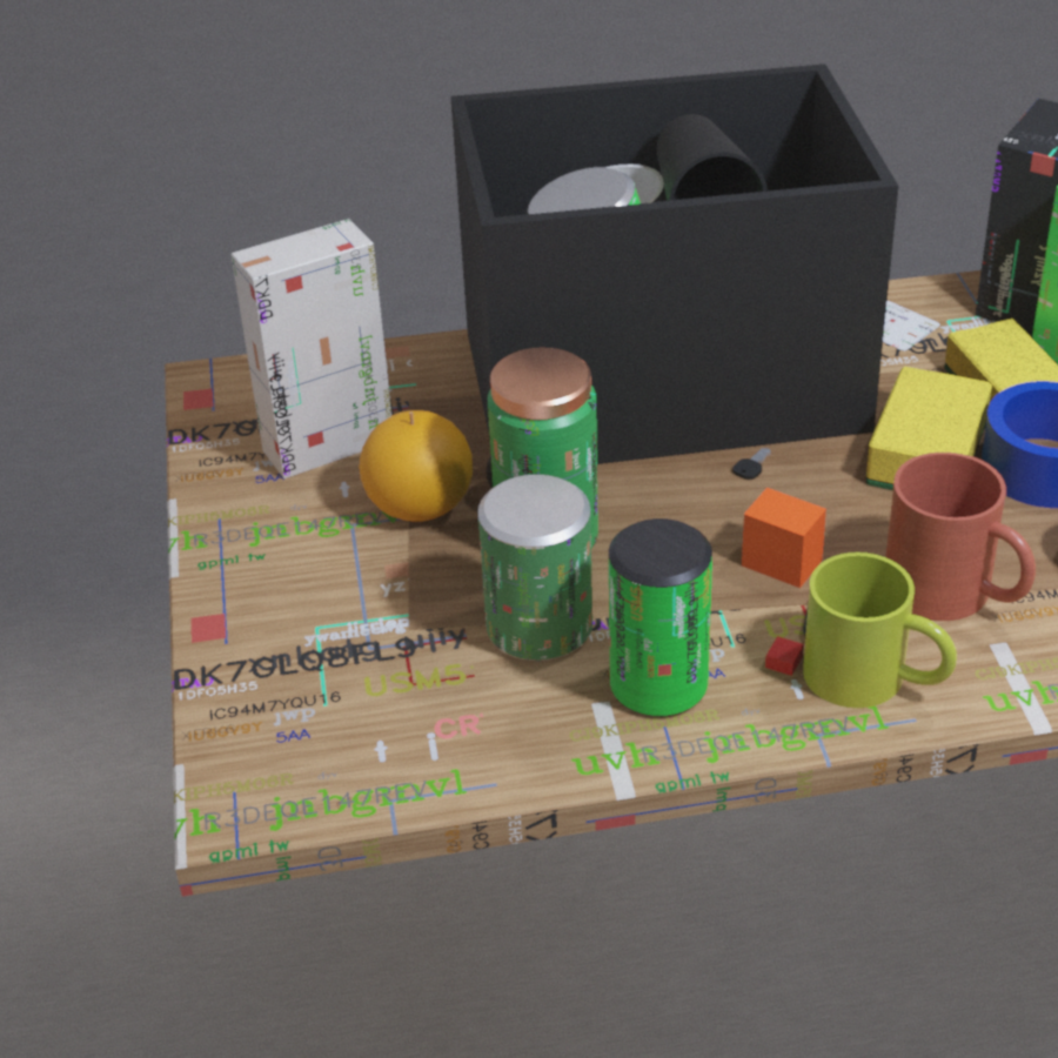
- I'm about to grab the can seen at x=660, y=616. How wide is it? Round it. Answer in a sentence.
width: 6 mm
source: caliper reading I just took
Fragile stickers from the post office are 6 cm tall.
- It looks closer to 6 cm, so I'd double-check that 6 mm.
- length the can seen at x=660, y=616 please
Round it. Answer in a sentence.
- It's 13 cm long.
